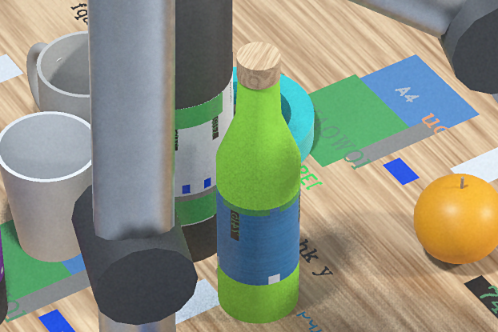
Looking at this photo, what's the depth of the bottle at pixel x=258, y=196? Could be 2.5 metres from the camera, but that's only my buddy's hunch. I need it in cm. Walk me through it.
Actual span ≈ 5.9 cm
Endpoints: (216, 182), (300, 182)
Span in pixels = 300 - 216 = 84 px
Focal length ≈ 2570 px
Distance from the camera = focal length · actual span / span in pixels = 2570 · 5.9 / 84 = 180.5 cm
